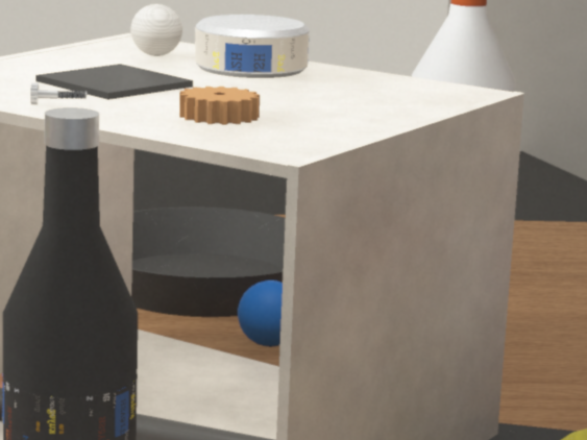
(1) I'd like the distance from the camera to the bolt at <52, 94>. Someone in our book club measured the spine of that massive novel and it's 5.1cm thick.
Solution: 113.6cm from the camera.
